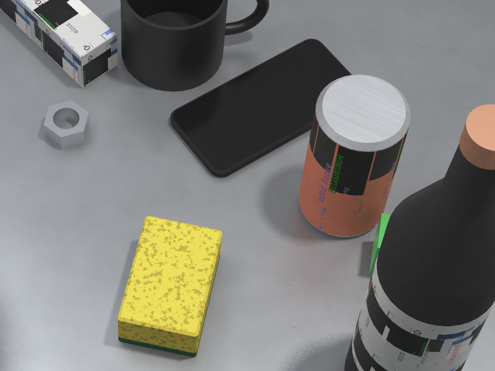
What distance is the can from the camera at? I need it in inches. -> about 35.1 inches
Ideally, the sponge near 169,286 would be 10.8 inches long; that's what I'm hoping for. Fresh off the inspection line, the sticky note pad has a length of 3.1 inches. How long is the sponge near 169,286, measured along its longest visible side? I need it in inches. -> about 3.7 inches
